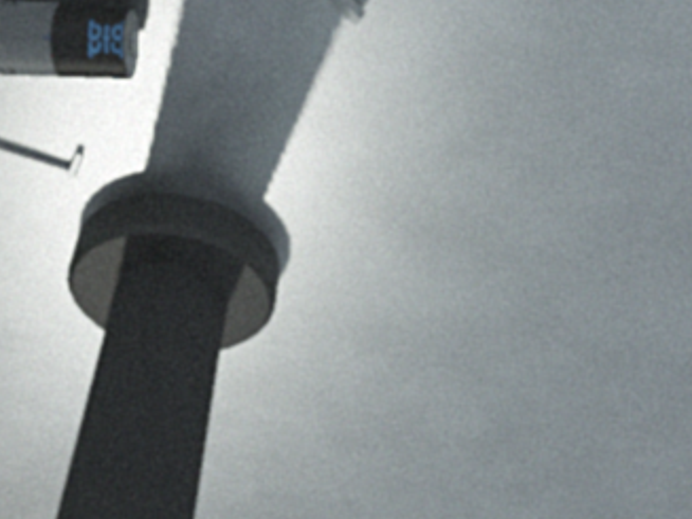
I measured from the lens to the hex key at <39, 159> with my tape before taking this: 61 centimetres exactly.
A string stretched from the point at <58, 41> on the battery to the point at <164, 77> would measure 6.5 centimetres.
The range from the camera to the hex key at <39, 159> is 61 centimetres.
